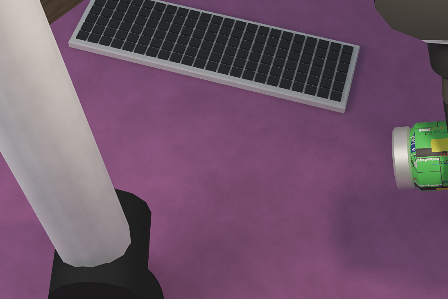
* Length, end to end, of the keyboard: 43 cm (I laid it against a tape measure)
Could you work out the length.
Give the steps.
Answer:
Physical span ≈ 43.0 cm (given)
No estimate is needed, so the answer is 43.0 cm.
